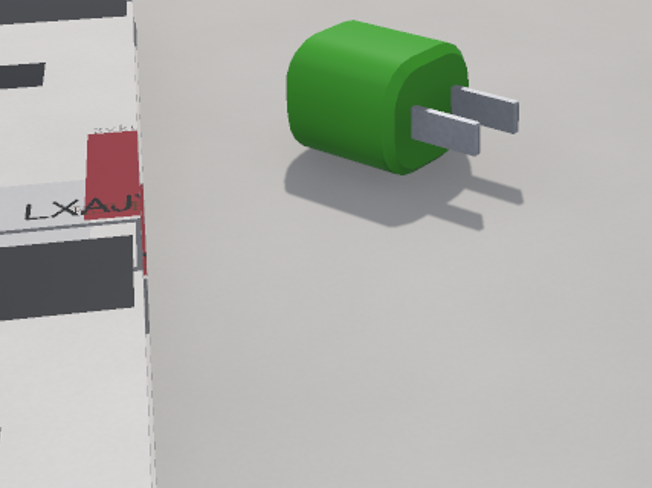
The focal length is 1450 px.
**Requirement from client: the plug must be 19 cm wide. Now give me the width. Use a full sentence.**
The physical width of the plug comes out to 2.6 cm.

